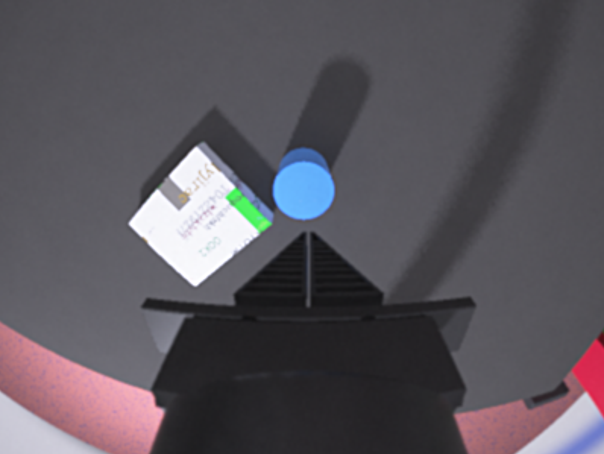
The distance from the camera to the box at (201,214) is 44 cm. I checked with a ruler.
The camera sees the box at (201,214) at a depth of 44 cm.
